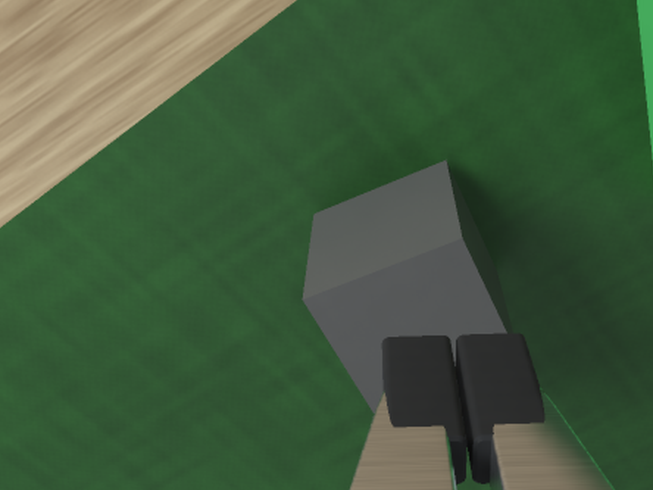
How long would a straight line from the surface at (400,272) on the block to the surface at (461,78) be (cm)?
The 3D distance between the surface at (400,272) on the block and the surface at (461,78) comes to 5.2 centimetres.
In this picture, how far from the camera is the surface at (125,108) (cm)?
The distance between the lens and the surface at (125,108) is 18.8 centimetres.
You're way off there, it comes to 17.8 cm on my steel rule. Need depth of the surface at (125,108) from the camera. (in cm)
The surface at (125,108) has a depth from the camera of 17.8 centimetres.
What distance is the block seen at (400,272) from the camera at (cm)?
Along the camera's viewing axis, the block seen at (400,272) is 15.5 centimetres out.
